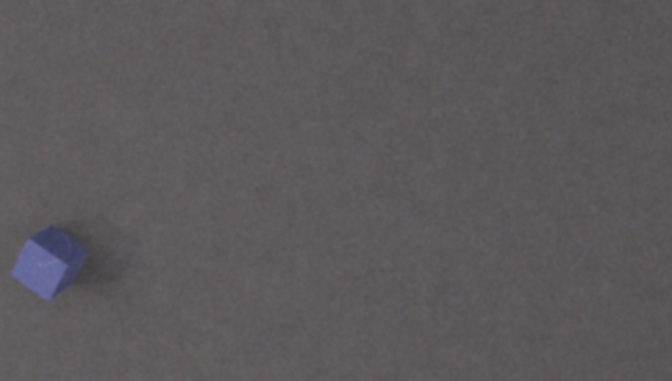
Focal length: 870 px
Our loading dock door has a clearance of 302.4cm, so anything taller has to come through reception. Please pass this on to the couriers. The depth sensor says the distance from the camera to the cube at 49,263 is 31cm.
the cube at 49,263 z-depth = 31cm
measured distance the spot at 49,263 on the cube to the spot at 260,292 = 7.9cm
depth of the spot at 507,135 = 28.6cm
